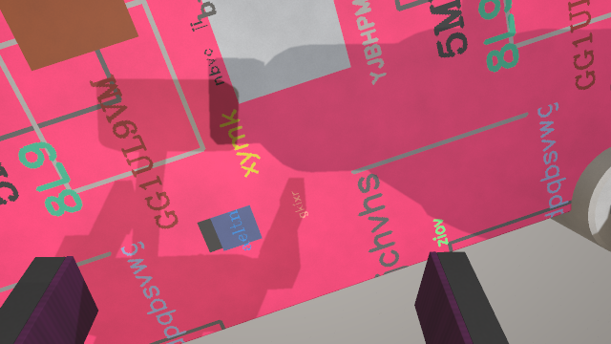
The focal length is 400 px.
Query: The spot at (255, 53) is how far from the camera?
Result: About 25.7cm.
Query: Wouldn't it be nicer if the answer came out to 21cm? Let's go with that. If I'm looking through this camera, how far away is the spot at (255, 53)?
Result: Approximately 25.7cm.
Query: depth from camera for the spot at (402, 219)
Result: Maybe 30.4cm.
